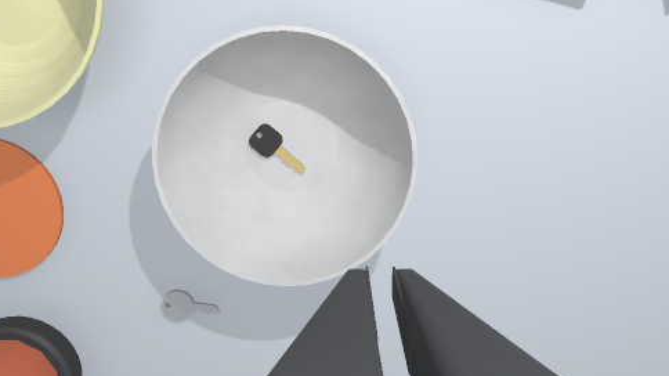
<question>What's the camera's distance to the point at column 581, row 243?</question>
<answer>0.447m</answer>
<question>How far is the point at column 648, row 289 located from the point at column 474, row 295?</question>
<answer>0.129m</answer>
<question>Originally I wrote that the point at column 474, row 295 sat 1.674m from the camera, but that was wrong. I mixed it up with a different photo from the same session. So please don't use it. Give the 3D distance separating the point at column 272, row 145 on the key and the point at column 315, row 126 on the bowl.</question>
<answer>0.033m</answer>
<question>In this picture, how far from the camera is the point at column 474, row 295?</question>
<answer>0.457m</answer>
